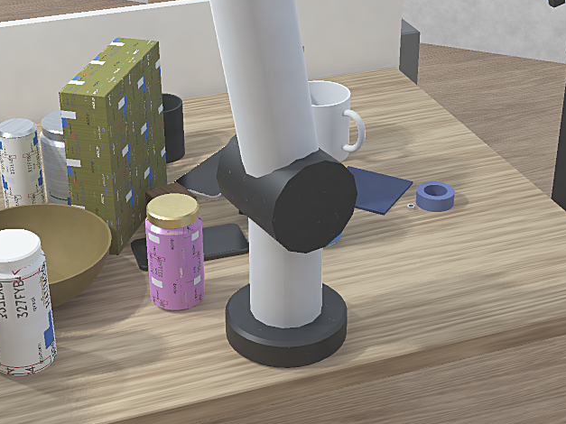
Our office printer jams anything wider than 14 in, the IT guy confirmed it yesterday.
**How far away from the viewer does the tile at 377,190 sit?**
Close to 61.2 in.

